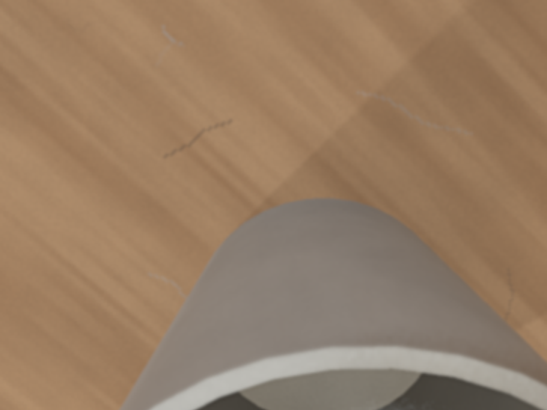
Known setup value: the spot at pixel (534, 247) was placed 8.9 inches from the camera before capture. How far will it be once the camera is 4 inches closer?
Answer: 4.9 inches
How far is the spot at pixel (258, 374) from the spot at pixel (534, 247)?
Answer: 5.4 inches
